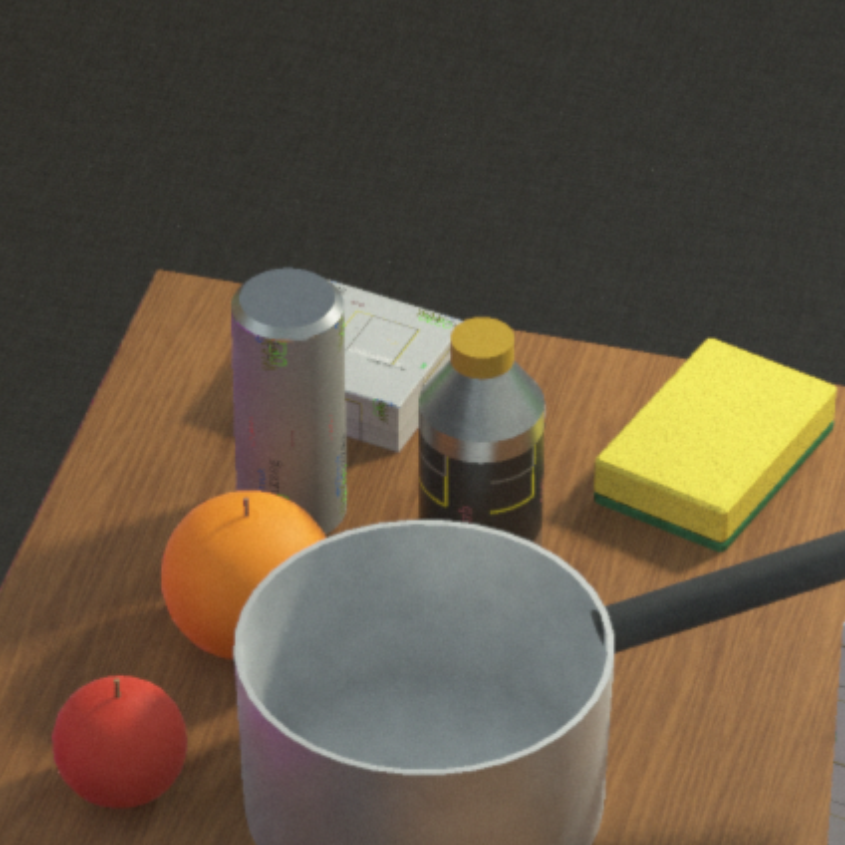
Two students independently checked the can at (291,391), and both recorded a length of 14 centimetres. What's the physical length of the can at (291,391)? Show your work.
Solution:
Physical size = 14.0 cm (your figure)
Answer: 14.0 cm
